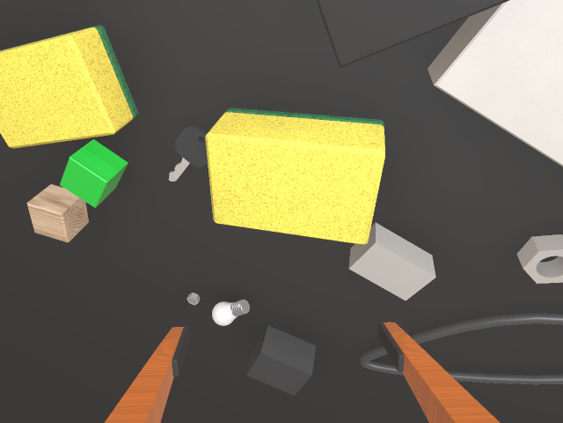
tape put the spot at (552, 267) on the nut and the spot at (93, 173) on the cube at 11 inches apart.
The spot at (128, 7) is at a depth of 8 inches.
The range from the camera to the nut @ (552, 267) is 9 inches.
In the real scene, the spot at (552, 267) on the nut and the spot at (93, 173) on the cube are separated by 11 inches, point to point.
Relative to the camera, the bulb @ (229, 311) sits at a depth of 12 inches.
